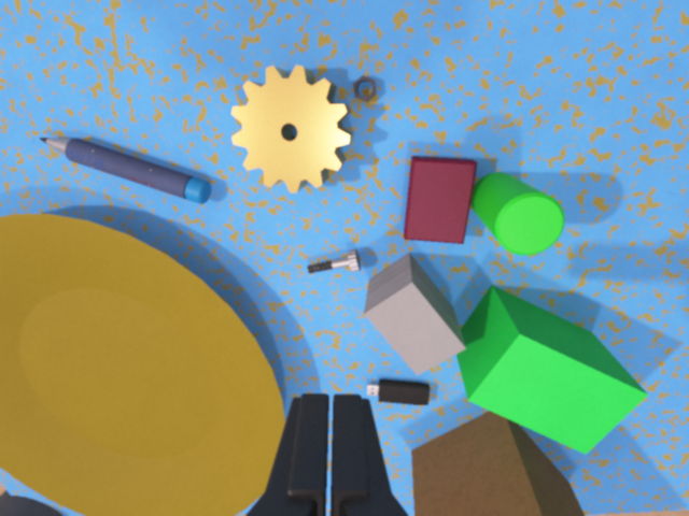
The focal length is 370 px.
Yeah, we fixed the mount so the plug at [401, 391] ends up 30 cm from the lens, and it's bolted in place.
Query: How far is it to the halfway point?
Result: 15 cm
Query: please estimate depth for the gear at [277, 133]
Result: 22.1 cm
